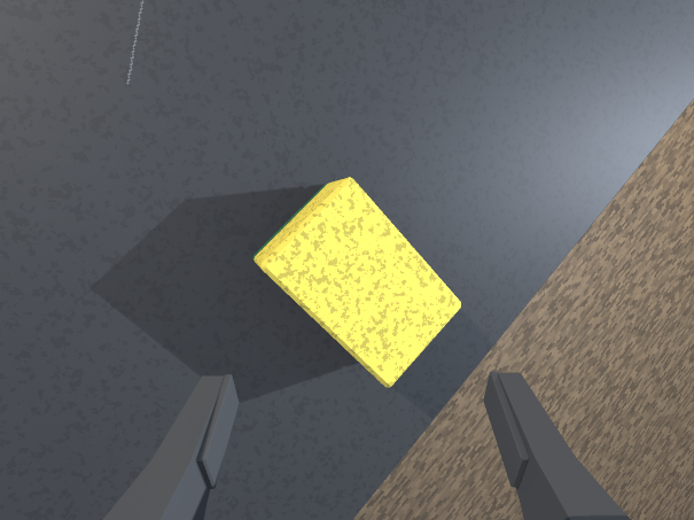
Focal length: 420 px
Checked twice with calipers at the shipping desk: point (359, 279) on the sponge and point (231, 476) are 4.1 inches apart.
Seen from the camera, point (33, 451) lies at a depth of 6 inches.
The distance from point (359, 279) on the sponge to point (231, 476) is 4.1 inches.
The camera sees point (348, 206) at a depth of 5.8 inches.
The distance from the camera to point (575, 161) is 8.5 inches.
